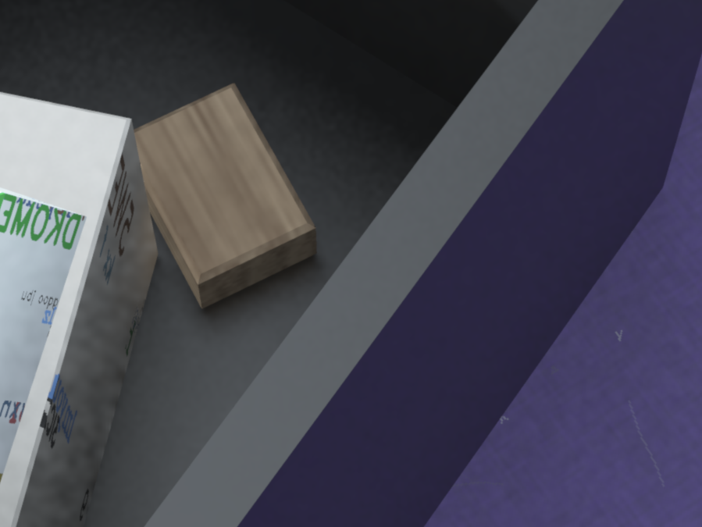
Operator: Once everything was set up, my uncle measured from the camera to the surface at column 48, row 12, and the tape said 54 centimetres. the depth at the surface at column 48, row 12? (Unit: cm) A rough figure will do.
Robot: 54 centimetres.
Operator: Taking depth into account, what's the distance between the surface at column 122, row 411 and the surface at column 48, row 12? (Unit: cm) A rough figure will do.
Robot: Approx. 9 centimetres.
